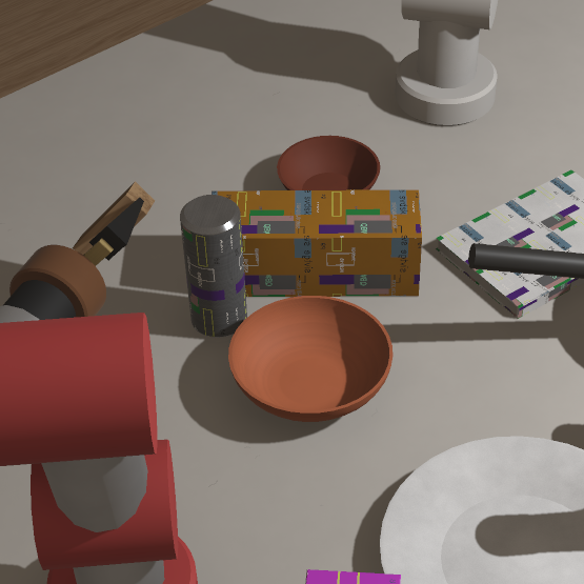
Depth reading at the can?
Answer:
1.23 m or so.
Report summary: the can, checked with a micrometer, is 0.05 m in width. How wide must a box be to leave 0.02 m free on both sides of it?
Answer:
Going by the figure you gave, it's 0.09 m.
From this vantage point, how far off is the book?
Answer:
Depth: 1.34 m.
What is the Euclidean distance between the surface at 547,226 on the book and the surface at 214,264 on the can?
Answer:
Straight line: 0.35 m.
